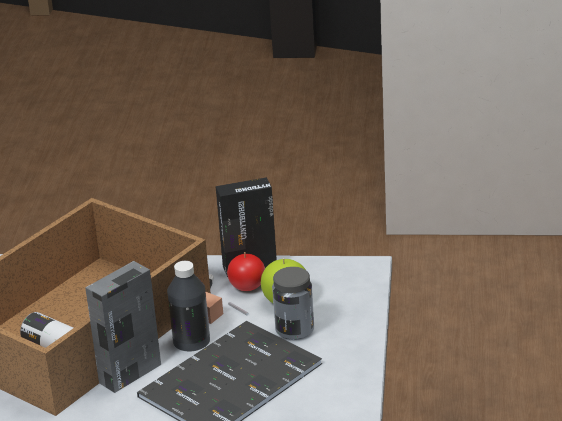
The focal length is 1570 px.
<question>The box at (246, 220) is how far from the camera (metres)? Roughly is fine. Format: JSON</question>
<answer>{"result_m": 2.7}</answer>
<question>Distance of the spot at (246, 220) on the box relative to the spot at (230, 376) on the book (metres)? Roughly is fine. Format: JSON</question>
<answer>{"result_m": 0.3}</answer>
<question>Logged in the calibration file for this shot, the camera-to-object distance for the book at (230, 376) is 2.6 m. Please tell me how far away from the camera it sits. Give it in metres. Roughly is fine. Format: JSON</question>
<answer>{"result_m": 2.6}</answer>
